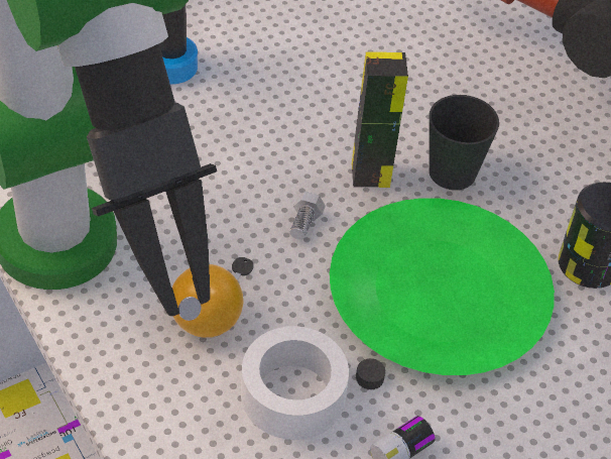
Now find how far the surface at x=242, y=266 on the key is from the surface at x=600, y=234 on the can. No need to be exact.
The distance is about 41 cm.
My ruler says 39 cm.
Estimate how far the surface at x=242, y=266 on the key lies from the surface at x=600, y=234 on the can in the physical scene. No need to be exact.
It comes to 39 cm.
